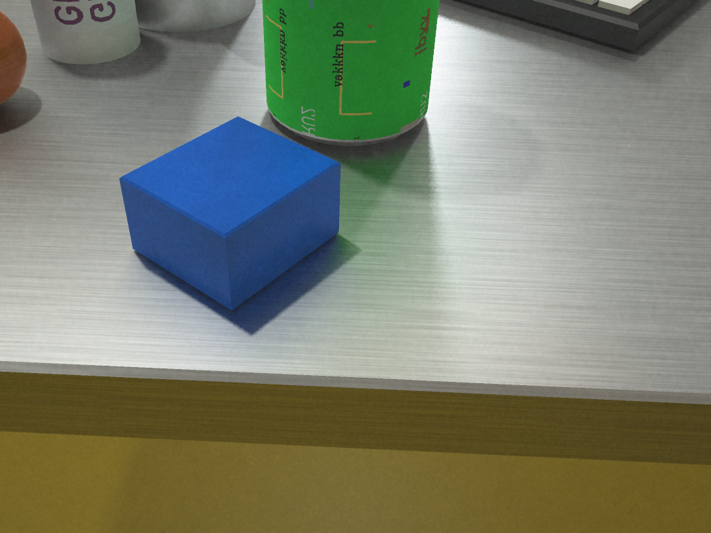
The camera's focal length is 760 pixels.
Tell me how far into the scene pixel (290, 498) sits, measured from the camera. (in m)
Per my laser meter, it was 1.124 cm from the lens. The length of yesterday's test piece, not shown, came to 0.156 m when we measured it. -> That 1.124 cm doesn't fit this picture. I'd estimate 1.124 m.
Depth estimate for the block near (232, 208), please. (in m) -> 0.212 m
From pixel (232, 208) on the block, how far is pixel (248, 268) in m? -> 0.018 m
